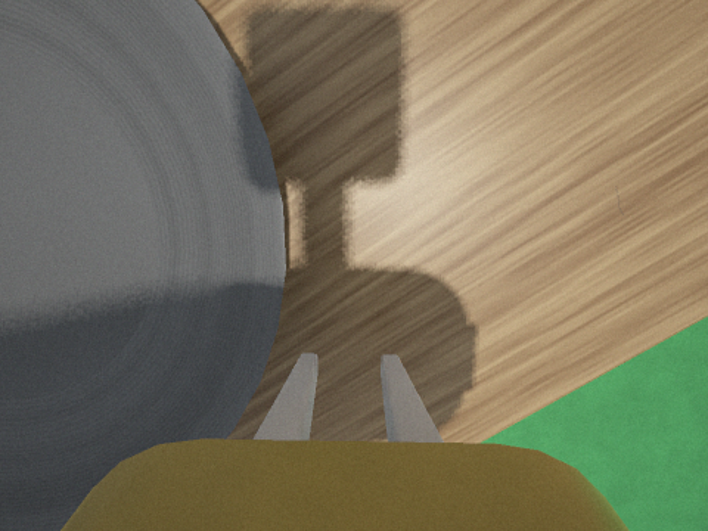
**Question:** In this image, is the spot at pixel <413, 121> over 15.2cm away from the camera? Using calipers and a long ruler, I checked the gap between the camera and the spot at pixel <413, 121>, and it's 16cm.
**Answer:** Yes.

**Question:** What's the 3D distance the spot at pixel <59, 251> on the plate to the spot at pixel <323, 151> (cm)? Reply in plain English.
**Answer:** 9.6cm

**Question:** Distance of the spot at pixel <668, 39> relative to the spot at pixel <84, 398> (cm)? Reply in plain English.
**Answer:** It comes to 22.7cm.

